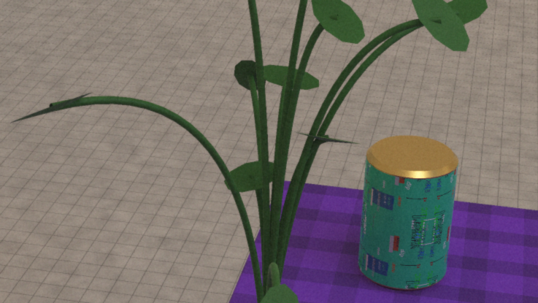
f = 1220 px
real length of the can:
12.6 centimetres
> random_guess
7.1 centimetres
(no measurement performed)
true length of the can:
12.6 centimetres
